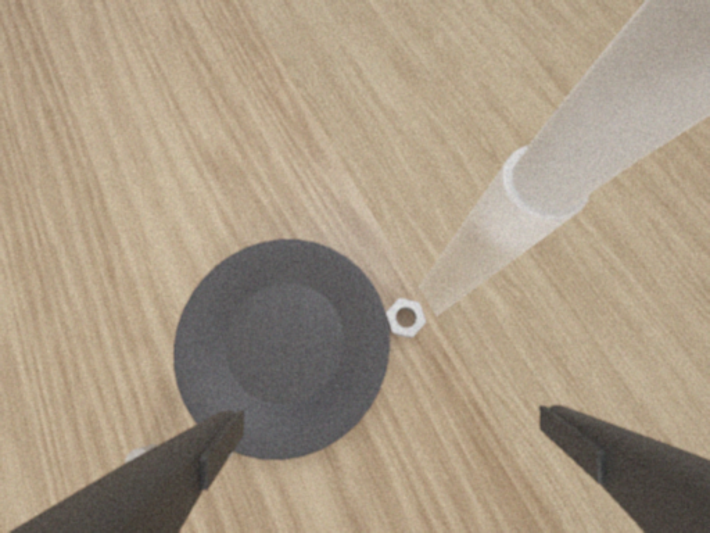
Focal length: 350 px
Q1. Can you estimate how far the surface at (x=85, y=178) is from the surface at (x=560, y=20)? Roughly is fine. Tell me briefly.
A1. They're about 168 centimeters apart.

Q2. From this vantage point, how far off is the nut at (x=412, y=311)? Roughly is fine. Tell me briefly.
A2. Looks like 33 centimeters.

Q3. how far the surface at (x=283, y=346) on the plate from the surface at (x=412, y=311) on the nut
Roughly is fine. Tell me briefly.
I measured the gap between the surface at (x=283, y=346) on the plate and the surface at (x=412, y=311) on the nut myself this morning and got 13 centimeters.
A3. From what you told me, 13 centimeters.

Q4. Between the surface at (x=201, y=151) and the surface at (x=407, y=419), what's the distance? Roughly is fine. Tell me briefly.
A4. 37 centimeters

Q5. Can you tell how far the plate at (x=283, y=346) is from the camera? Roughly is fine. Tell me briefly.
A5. 34 centimeters.

